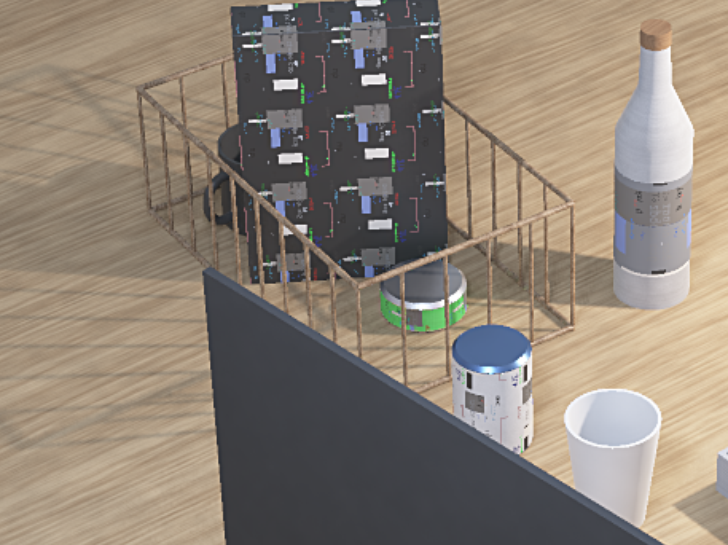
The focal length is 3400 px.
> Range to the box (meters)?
3.28 m
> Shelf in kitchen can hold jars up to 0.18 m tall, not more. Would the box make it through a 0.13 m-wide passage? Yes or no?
no
